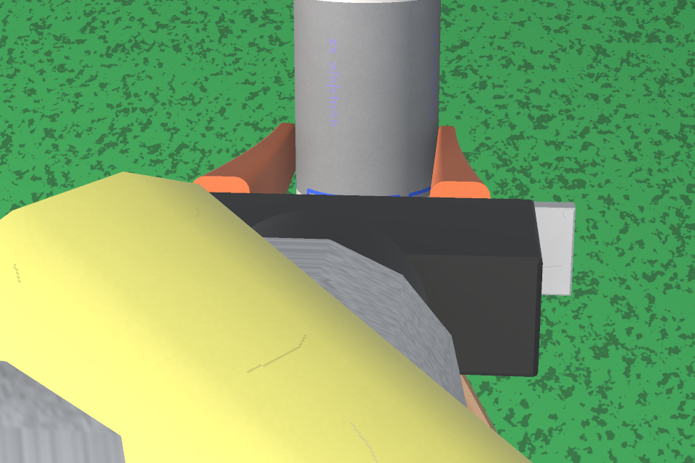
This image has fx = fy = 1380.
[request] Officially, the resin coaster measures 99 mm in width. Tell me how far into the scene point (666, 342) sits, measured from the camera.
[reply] 1505 mm
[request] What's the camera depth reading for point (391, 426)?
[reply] 173 mm
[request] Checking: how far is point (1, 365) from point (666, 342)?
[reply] 1394 mm
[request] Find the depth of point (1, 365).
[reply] 171 mm
